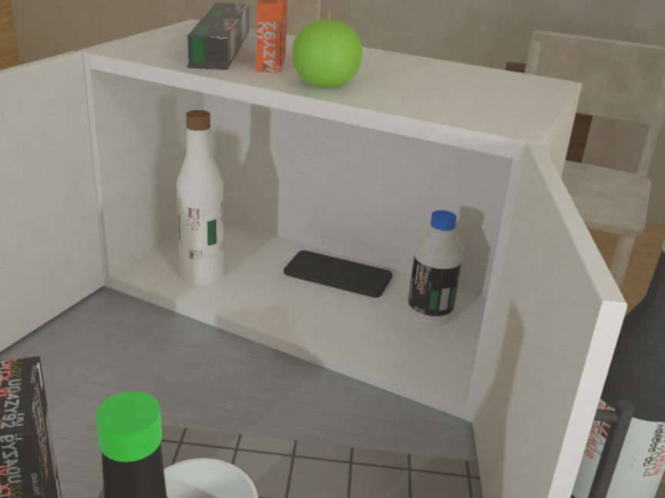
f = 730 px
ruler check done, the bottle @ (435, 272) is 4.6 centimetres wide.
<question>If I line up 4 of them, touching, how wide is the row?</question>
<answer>18.4 centimetres</answer>
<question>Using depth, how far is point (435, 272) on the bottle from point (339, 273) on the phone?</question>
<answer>13.8 centimetres</answer>
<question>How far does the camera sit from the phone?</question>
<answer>83.3 centimetres</answer>
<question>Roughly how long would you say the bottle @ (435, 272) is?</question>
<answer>12.2 centimetres</answer>
